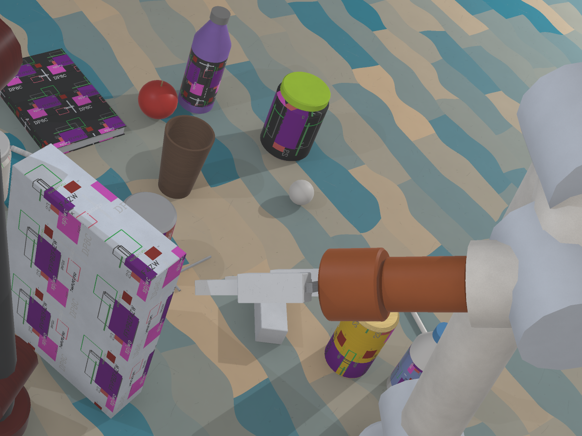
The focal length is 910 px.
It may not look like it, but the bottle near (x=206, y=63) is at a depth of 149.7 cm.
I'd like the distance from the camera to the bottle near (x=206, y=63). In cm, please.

149.7 centimeters

